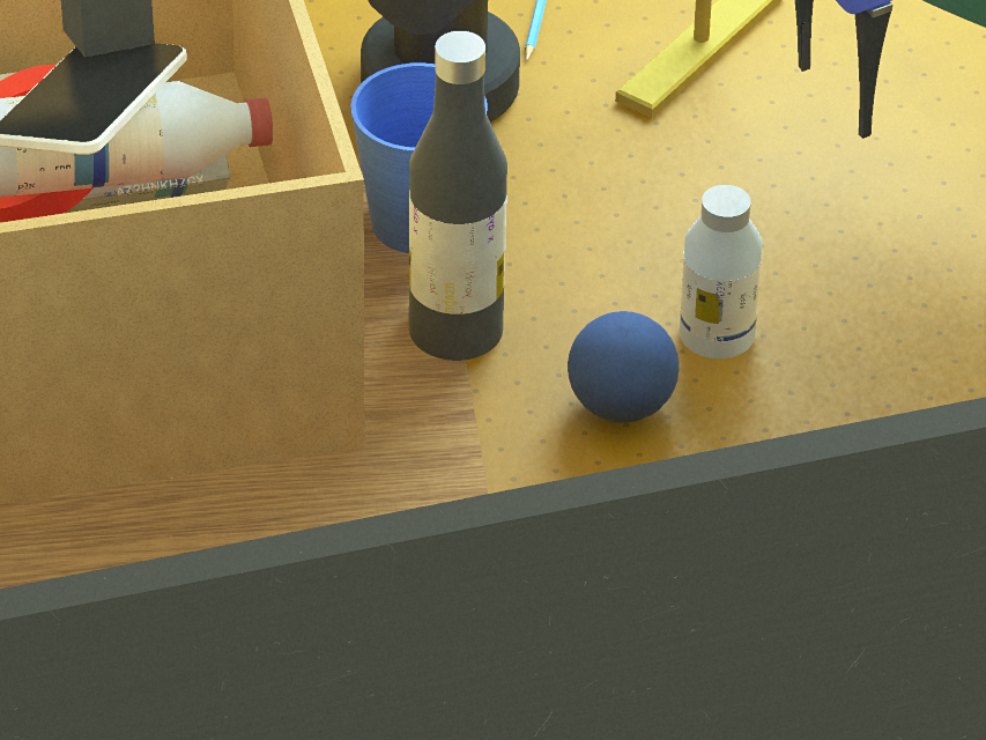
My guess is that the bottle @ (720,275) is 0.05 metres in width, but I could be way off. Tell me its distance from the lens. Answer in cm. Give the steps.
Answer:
Actual size ≈ 4.7 cm
Opposite edges: (684, 269), (760, 274)
Size in the image = √((760 − 684)² + (274 − 269)²) = 76 px
Focal length ≈ 4420 px
Depth = focal length × actual size ÷ size in the image = 4420 × 4.7 ÷ 76 = 273.3 cm
